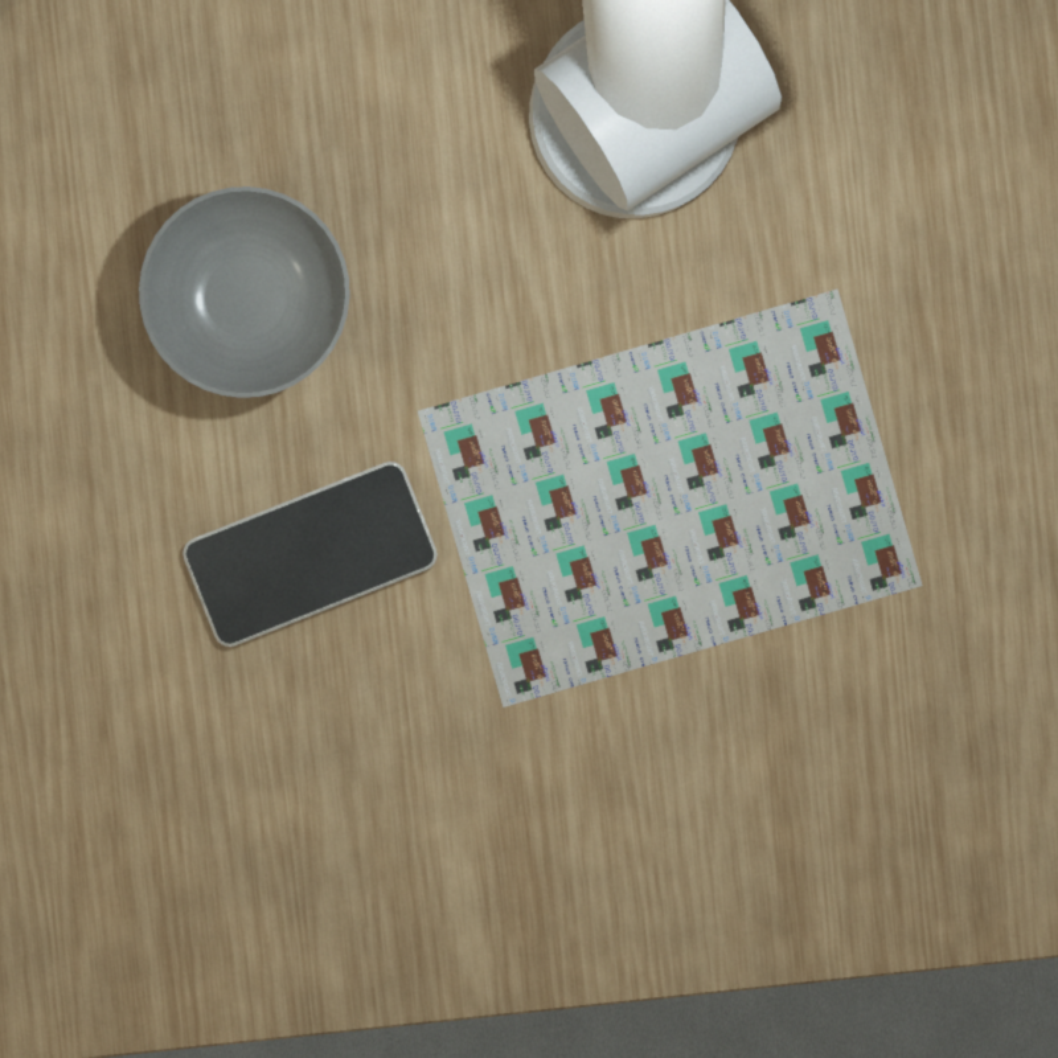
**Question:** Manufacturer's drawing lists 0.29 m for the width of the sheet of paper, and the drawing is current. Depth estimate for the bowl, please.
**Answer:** Roughly 2.56 m

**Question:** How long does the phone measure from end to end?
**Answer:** Roughly 0.22 m

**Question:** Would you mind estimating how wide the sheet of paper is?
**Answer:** 0.29 m

